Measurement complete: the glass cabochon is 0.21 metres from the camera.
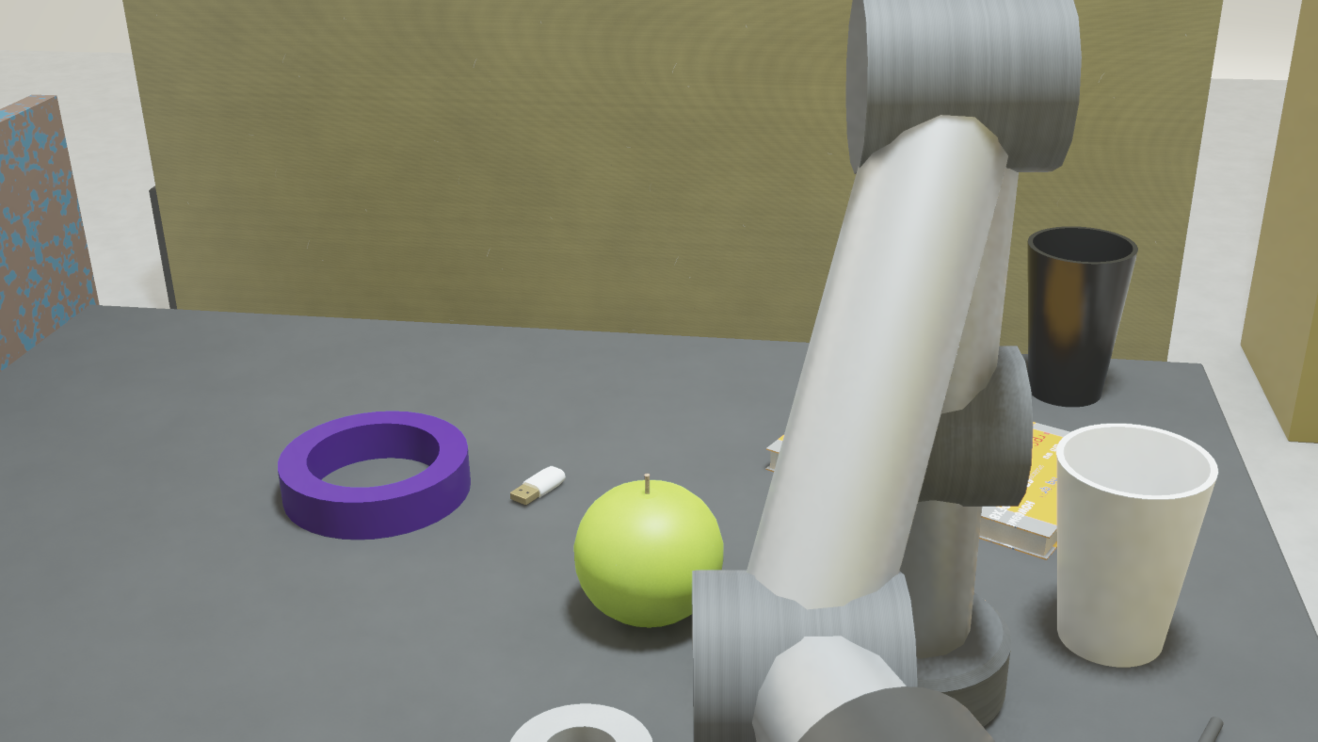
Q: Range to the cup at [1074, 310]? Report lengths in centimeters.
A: 87 centimetres
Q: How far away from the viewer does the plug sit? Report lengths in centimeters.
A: 80.9 centimetres
